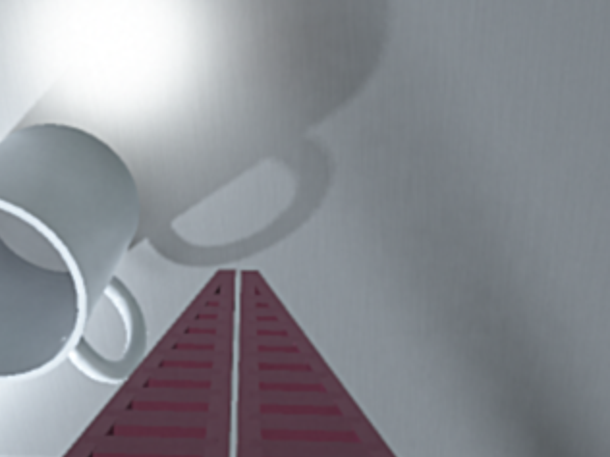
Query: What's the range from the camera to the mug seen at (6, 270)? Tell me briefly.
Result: Roughly 33.7 cm.
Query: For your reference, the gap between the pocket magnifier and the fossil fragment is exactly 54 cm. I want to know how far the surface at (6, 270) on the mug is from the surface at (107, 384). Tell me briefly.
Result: That's roughly 9.7 cm.
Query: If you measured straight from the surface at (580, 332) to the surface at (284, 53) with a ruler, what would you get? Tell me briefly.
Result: About 21.8 cm, straight-line.
